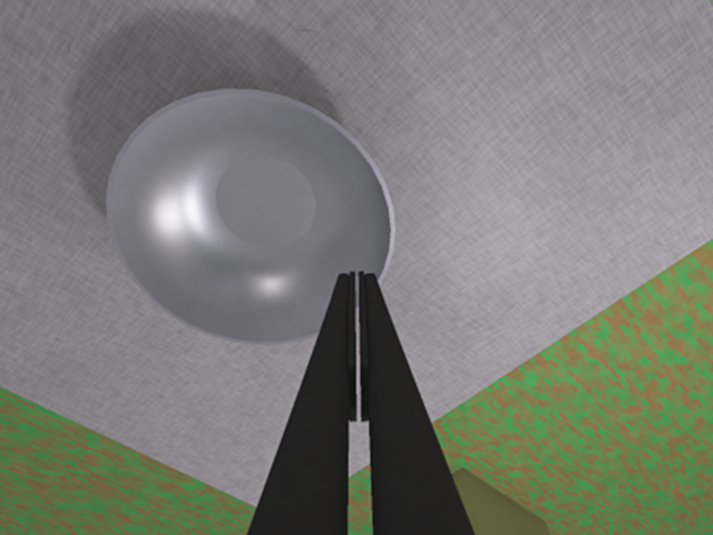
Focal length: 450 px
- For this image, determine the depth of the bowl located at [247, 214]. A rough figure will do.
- ~0.35 m
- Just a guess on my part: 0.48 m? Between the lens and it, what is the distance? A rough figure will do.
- ~0.35 m
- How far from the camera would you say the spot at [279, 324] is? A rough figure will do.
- ~0.36 m
